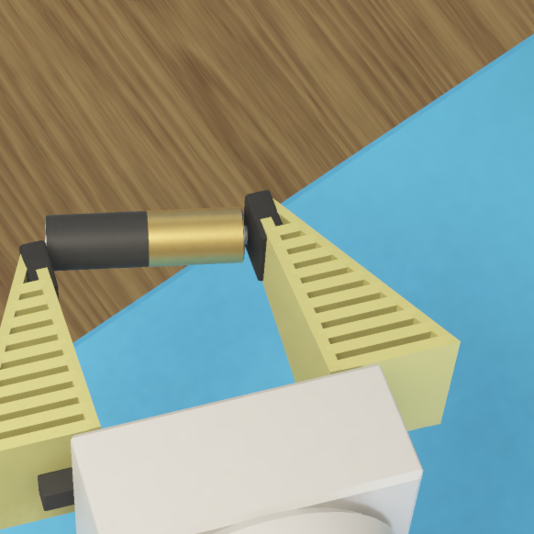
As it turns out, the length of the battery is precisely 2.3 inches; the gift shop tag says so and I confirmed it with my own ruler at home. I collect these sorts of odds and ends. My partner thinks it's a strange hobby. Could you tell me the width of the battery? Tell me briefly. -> 0.6 inches wide.
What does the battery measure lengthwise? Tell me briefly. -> 2.3 inches.
